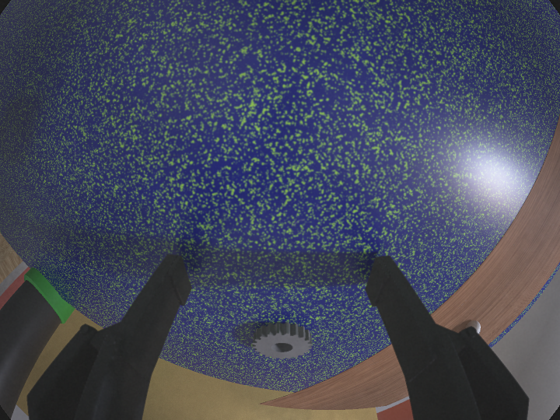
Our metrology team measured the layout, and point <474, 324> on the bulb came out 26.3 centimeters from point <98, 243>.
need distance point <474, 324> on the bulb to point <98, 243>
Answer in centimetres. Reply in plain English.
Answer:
Straight line: 26.3 centimeters.
